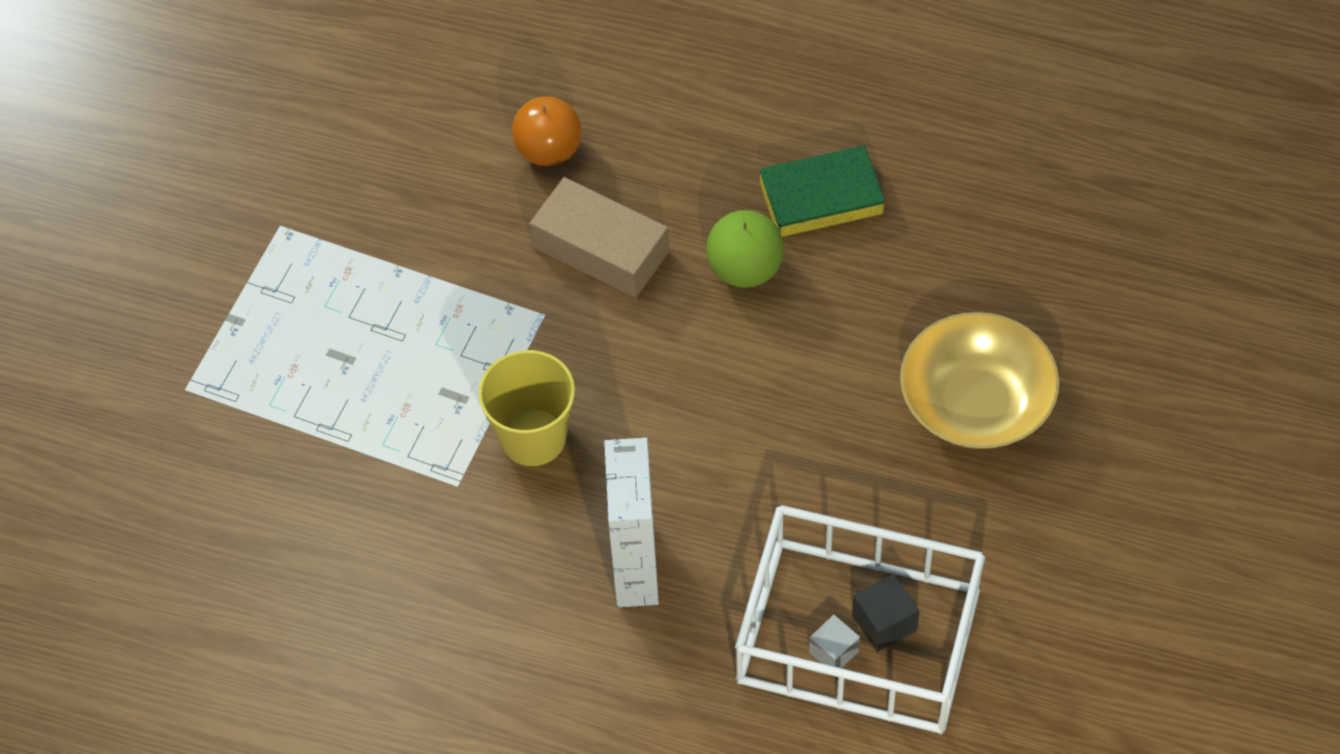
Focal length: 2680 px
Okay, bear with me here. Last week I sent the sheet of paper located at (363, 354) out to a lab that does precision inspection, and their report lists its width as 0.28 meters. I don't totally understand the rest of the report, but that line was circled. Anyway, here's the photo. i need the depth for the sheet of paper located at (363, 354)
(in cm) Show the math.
Actual size ≈ 28.0 cm (your figure)
Endpoints: (234, 306), (477, 392)
Size in the image = sqrt((477 - 234)^2 + (392 - 306)^2) = 258 px
Depth = focal length * actual size / size in the image = 2680 * 28.0 / 258 = 290.9 cm
